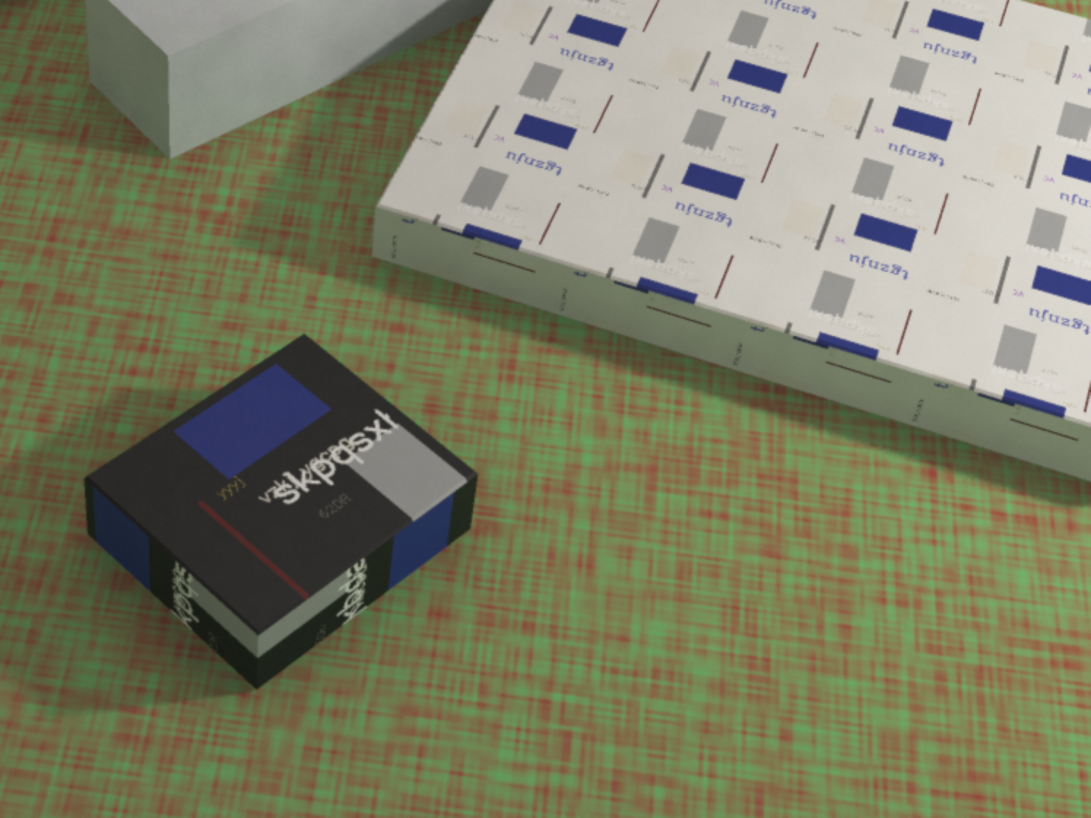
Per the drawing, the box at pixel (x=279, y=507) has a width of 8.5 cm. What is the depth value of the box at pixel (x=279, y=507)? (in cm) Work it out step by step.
True size ≈ 8.5 cm (your figure)
Edge pixels: (154, 595), (399, 411)
Size in pixels = √((399 − 154)² + (595 − 411)²) = 306 px
Focal length ≈ 2220 px
Distance = focal length × true size ÷ size in pixels = 2220 × 8.5 ÷ 306 = 61.7 cm
